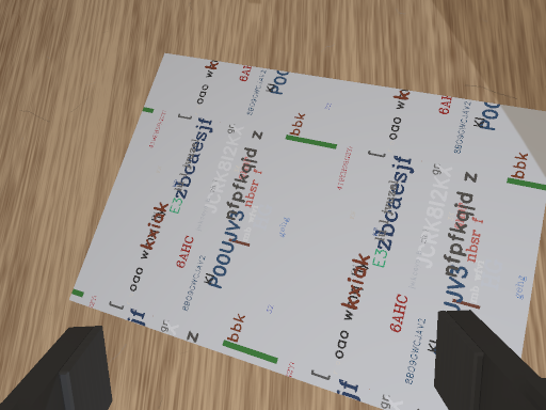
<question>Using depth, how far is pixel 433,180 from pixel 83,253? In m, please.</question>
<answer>That's roughly 0.258 m.</answer>
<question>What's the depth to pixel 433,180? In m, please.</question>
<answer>It's about 0.283 m away.</answer>
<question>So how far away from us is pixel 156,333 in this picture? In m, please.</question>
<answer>It's about 0.292 m away.</answer>
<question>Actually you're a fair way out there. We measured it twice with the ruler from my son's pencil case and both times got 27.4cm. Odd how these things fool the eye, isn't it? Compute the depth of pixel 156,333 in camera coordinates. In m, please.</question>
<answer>The depth is 0.274 m.</answer>
